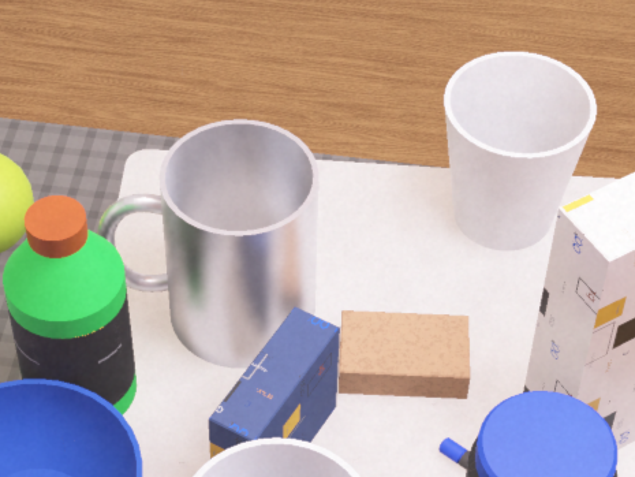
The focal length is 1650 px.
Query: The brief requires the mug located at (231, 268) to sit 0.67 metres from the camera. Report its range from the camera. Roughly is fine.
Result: 0.86 metres
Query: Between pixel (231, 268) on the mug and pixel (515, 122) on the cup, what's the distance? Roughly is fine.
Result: 0.23 metres
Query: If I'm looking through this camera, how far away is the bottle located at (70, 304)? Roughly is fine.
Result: 0.82 metres
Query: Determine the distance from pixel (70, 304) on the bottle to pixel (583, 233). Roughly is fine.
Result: 0.25 metres
